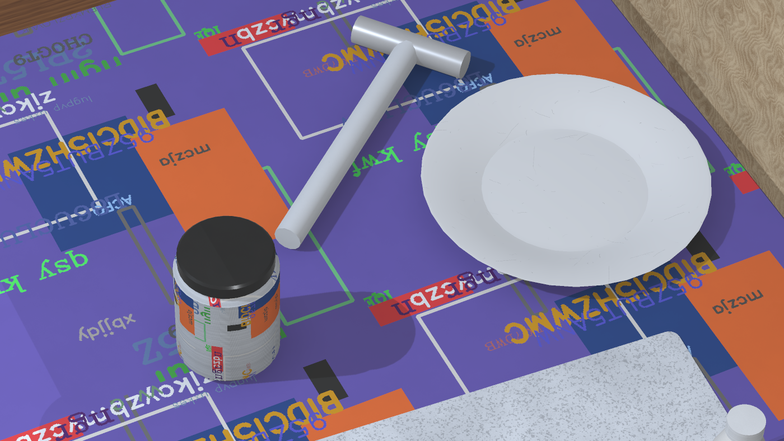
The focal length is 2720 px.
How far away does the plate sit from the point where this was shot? approx. 243cm
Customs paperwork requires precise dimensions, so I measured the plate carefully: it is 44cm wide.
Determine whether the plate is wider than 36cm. yes
